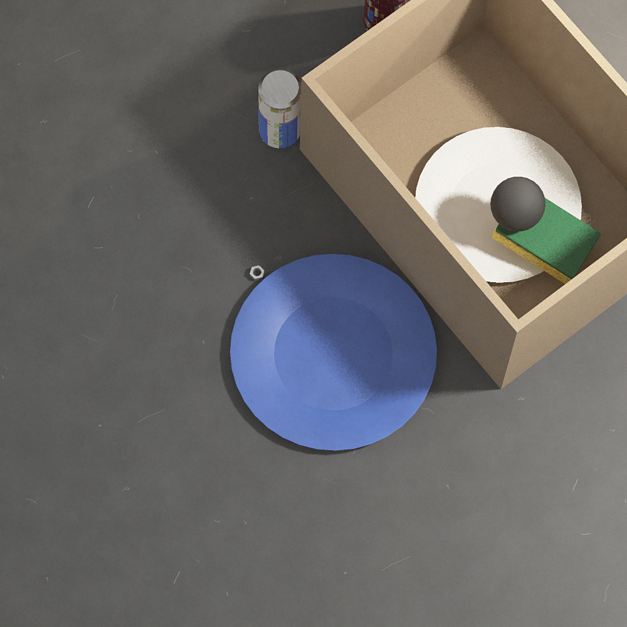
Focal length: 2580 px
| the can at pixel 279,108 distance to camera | 10.3 ft |
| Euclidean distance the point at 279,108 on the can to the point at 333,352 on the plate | 1 ft |
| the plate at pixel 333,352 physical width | 0.8 ft |
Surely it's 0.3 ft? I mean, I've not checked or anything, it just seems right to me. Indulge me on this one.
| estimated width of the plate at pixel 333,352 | 0.8 ft |
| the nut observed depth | 10.5 ft |
